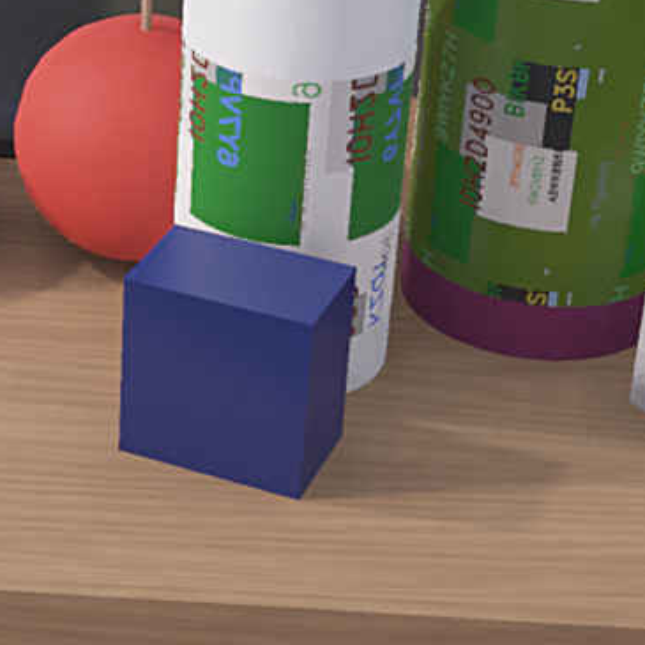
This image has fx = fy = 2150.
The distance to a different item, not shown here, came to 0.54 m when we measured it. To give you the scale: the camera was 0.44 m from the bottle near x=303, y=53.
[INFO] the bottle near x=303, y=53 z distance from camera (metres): 0.44
